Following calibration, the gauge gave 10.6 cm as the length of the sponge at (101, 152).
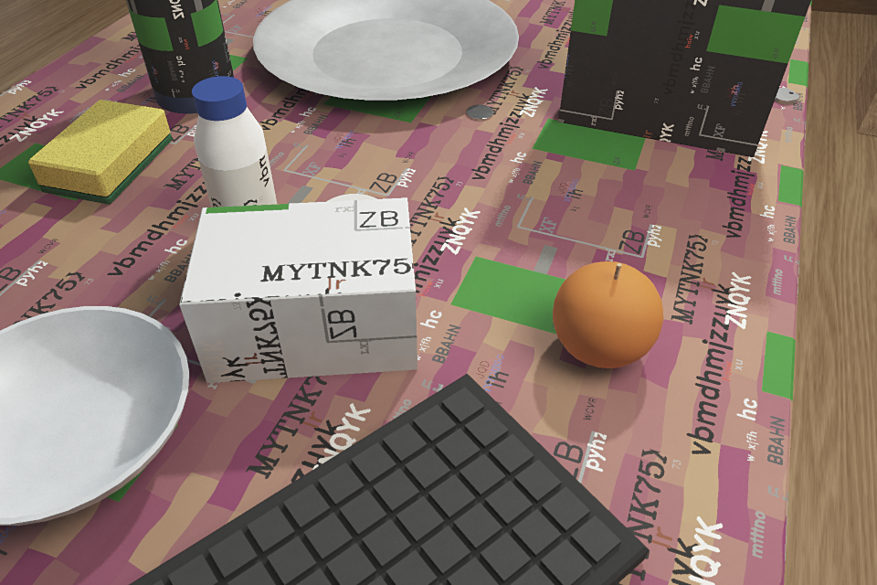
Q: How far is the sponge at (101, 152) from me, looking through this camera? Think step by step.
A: Physical size = 10.6 cm (from the question)
Edges: (55, 194), (156, 107)
Size in the image = √((156 - 55)² + (194 - 107)²) = 133 px
Focal length ≈ 720 px
Distance = focal length × physical size / size in the image = 720 × 10.6 / 133 = 57.4 cm
